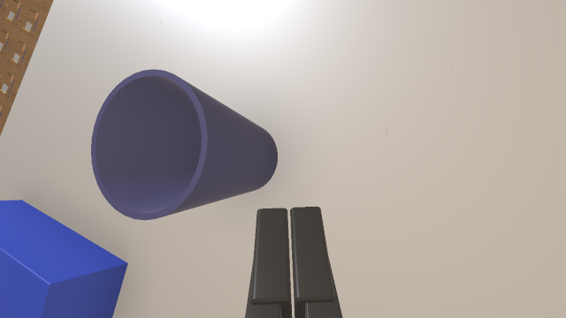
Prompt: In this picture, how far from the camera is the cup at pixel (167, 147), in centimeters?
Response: 20.6 cm

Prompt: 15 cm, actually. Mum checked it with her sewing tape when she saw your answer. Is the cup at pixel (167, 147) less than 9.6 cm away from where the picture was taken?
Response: No

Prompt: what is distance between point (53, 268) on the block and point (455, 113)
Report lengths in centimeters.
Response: 20.4 cm

